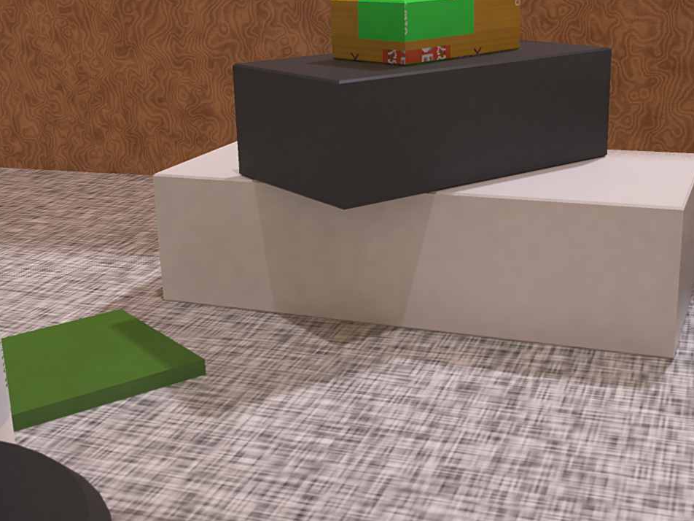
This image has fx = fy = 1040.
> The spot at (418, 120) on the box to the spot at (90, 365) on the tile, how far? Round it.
It's about 5 inches.
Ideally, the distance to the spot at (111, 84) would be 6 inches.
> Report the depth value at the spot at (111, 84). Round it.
I'd say 25 inches.
